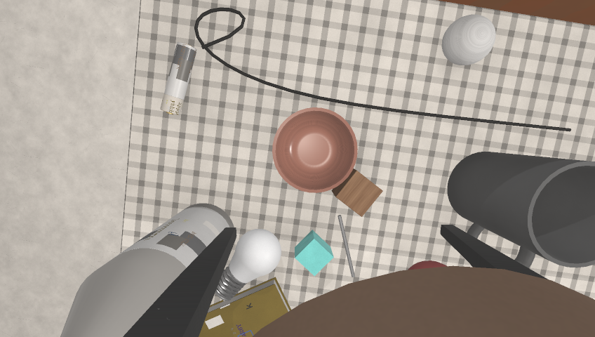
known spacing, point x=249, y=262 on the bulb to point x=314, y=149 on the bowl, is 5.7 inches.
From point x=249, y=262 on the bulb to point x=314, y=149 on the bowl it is 5.7 inches.
